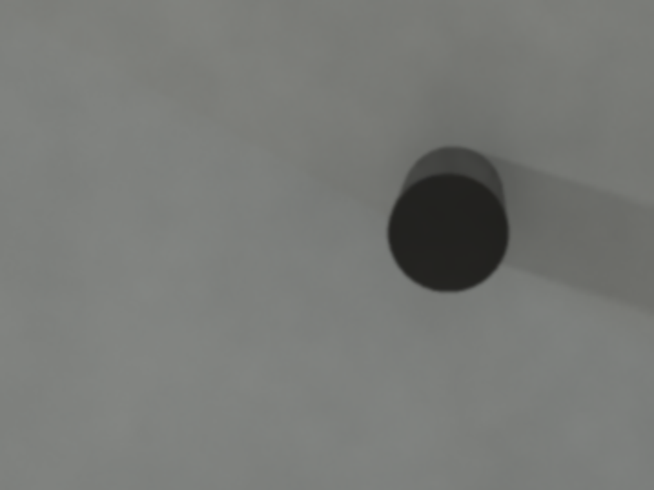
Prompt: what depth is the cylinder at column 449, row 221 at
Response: 9 inches

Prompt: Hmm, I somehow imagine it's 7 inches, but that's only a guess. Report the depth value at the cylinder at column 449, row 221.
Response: 9 inches

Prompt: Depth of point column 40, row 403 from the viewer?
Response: 12 inches

